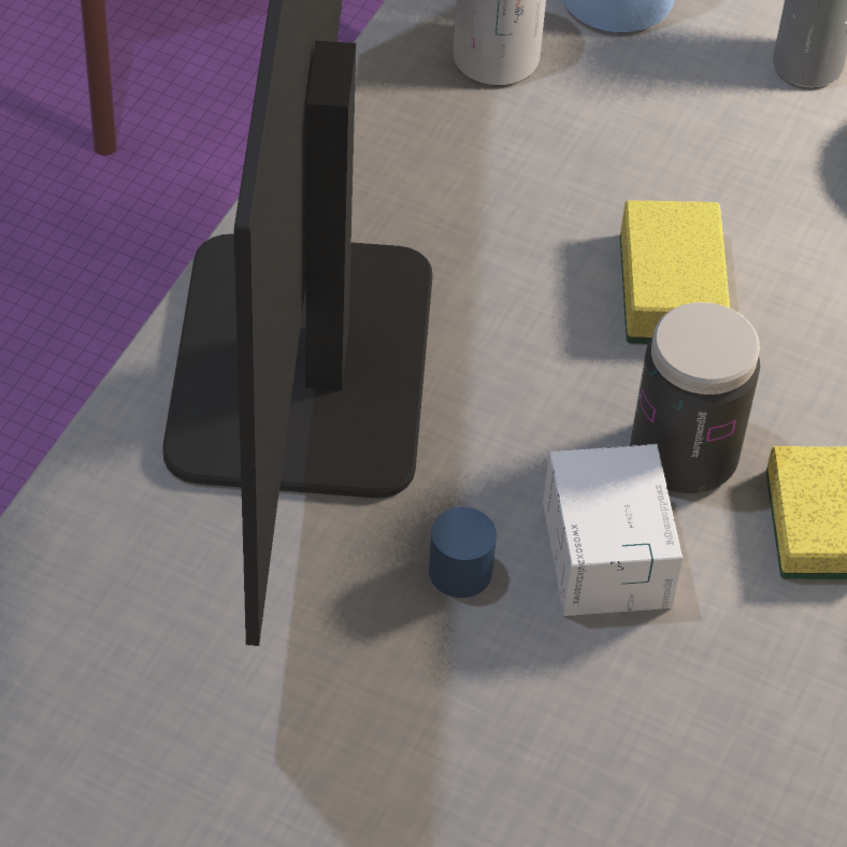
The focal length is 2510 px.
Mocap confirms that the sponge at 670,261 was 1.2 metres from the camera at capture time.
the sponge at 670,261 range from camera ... 1.2 metres
